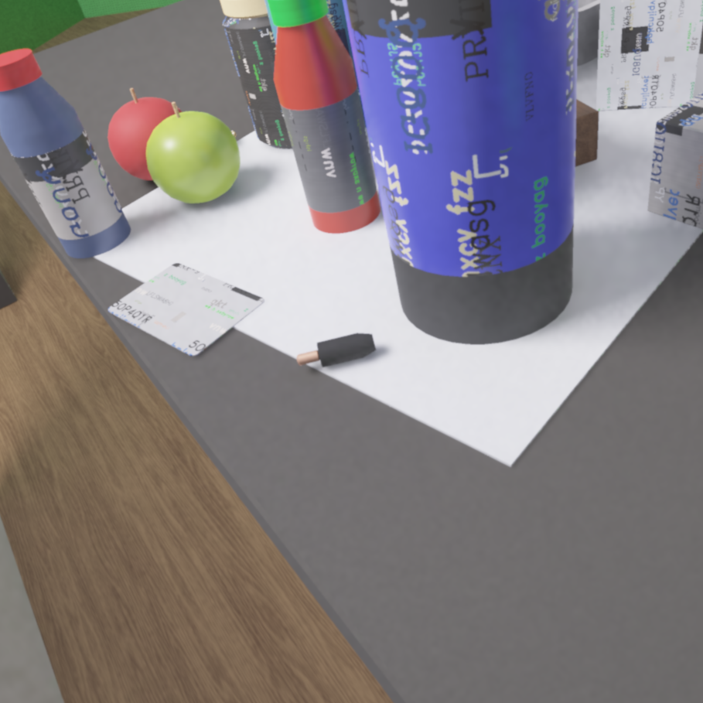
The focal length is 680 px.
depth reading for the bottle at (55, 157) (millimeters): 415
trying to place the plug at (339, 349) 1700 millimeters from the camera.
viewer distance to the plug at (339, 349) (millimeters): 321
